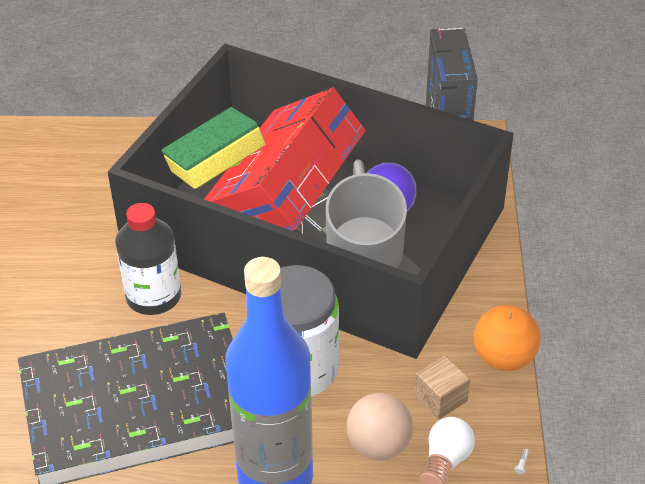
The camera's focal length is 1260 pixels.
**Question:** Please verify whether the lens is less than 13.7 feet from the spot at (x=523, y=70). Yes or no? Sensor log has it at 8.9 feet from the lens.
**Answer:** Yes

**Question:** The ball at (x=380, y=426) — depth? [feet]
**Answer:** 3.9

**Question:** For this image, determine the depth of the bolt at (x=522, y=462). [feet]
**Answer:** 4

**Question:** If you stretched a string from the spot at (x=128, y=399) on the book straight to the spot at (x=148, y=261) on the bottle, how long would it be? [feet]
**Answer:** 0.5

